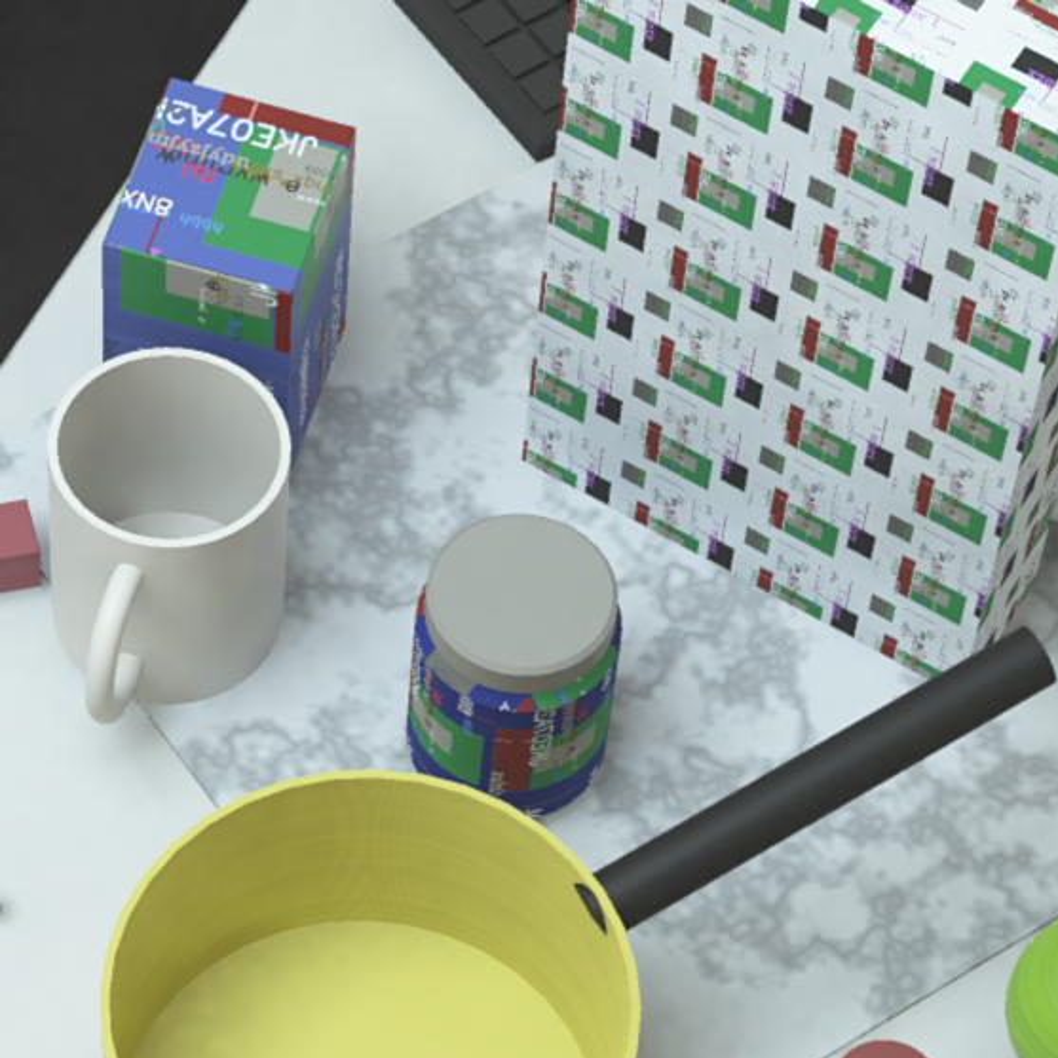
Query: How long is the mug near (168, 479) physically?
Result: around 0.4 feet
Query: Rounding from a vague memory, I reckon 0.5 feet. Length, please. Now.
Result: It measures roughly 0.4 feet.
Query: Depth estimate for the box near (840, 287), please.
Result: 5.5 feet.
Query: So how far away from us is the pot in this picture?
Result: Looks like 5.6 feet.
